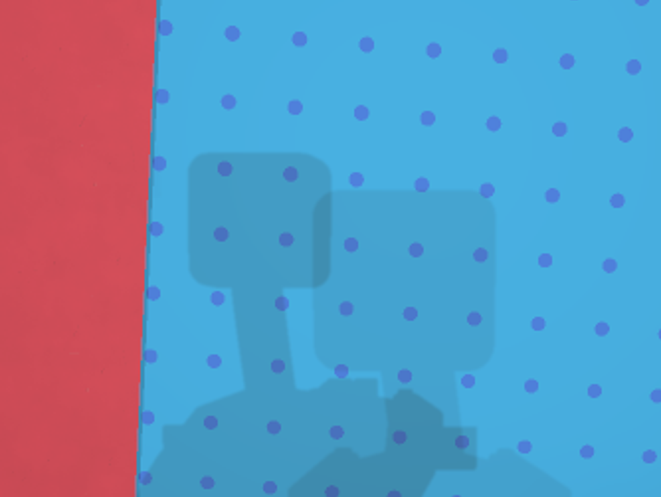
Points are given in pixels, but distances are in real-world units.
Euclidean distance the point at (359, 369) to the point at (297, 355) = 2.1 cm.
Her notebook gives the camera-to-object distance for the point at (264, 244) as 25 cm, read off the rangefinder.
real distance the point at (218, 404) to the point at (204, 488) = 3 cm.
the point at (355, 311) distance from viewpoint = 25.1 cm.
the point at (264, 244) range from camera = 25 cm.
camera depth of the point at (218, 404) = 25.7 cm.
